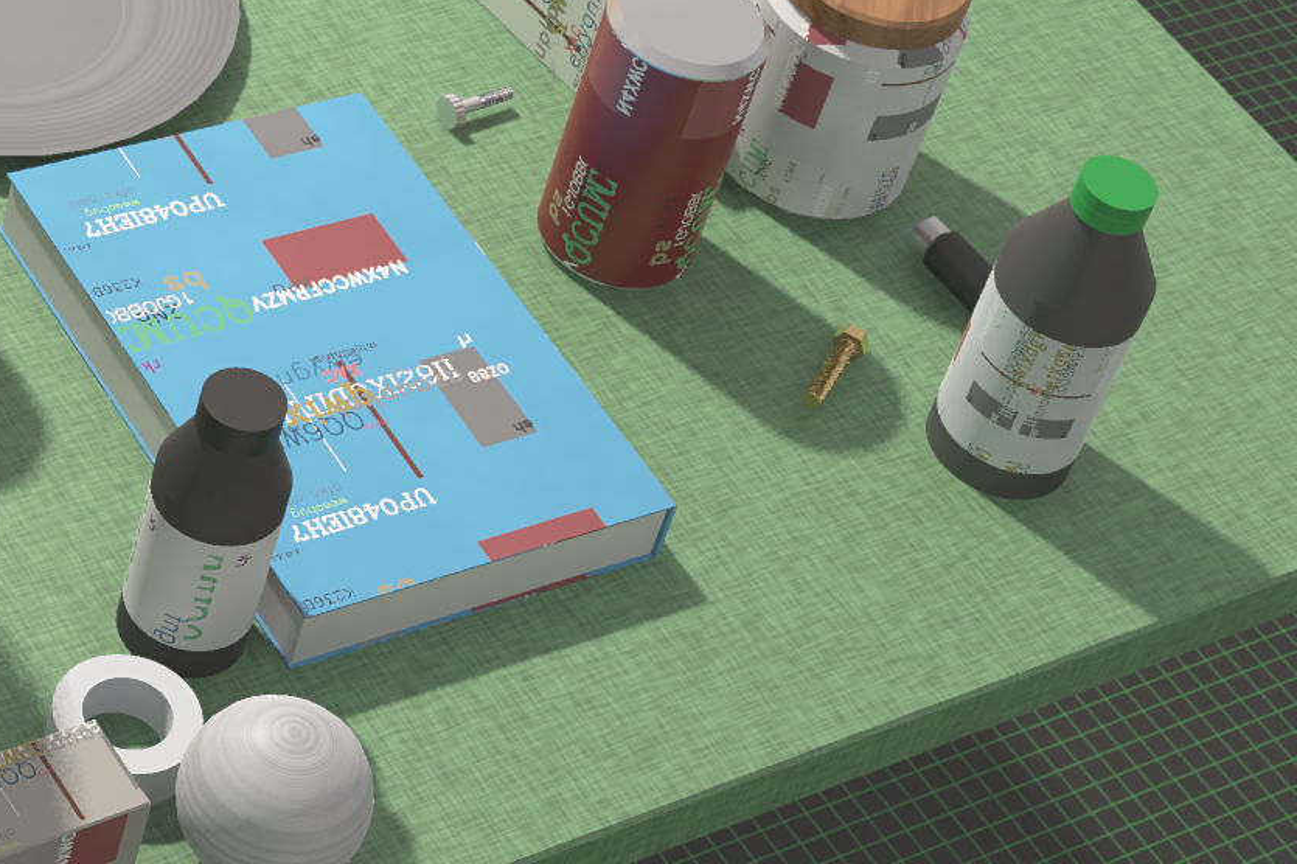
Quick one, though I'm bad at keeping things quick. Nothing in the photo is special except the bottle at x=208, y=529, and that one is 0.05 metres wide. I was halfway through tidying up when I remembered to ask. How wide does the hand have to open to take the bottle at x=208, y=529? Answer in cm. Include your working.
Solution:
Actual size: about 5.0 cm (given)
Answer: 5.0 cm
